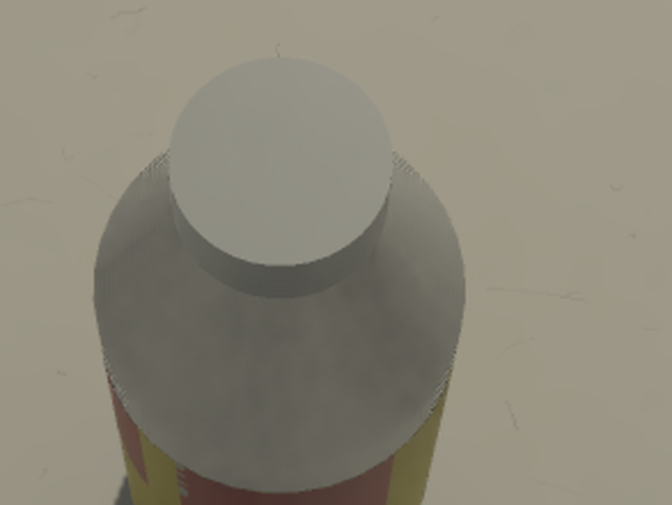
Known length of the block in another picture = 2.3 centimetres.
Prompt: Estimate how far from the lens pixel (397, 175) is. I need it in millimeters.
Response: 364

